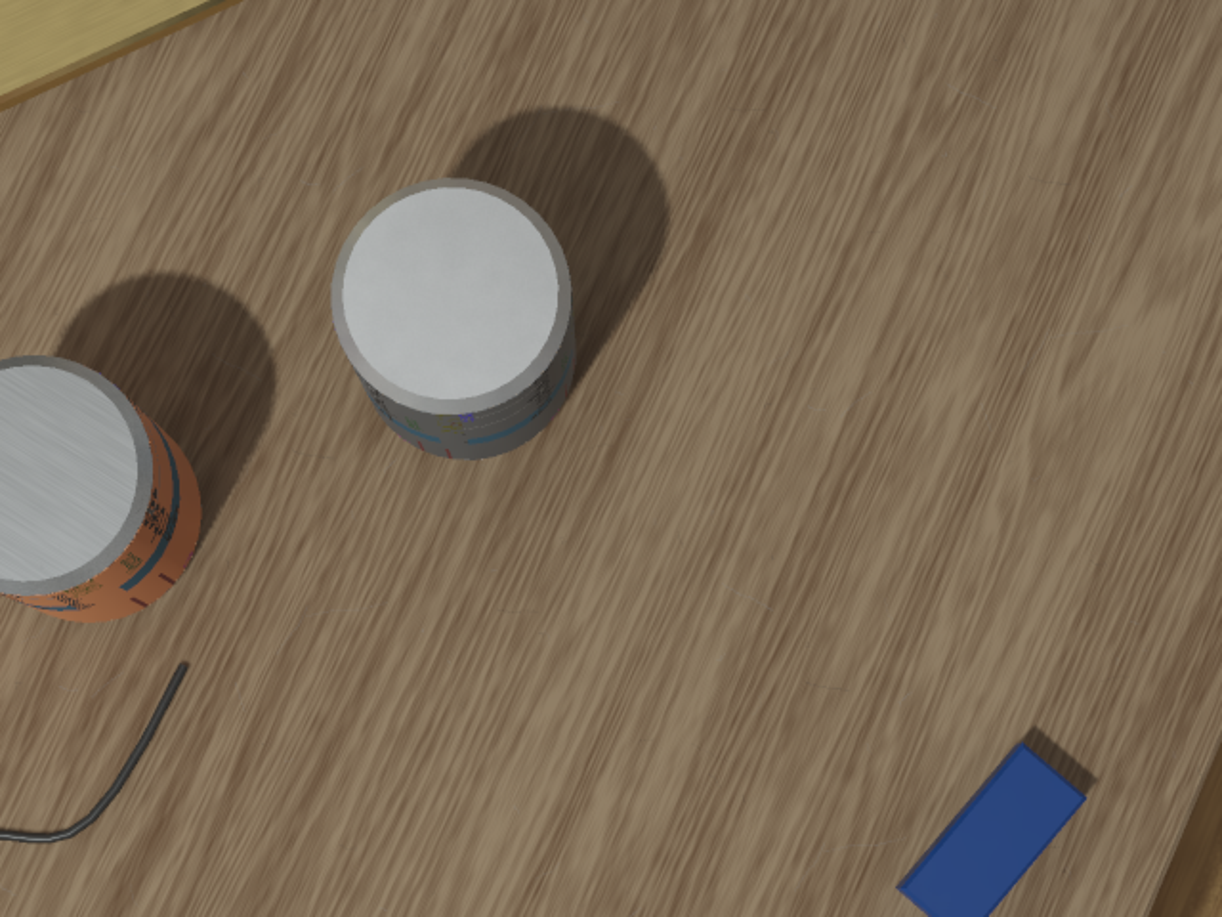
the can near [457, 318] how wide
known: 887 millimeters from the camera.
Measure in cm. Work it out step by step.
Distance ≈ 88.7 cm (given)
Endpoints: (356, 369), (566, 264)
Apparent span = √((566 - 356)² + (369 - 264)²) = 235 px
Focal length ≈ 2790 px
Physical span = distance × apparent span / focal length = 88.7 × 235 / 2790 = 7.5 cm
